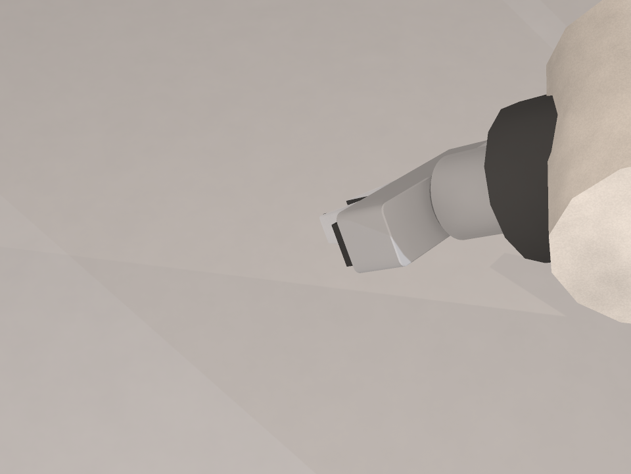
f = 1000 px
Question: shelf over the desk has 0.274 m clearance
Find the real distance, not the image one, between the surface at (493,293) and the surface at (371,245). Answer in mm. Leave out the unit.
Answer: 1098

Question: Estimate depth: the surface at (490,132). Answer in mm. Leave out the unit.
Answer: 473

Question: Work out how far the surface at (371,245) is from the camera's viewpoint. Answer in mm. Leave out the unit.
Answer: 499

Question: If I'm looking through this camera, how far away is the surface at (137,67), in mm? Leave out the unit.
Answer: 1948

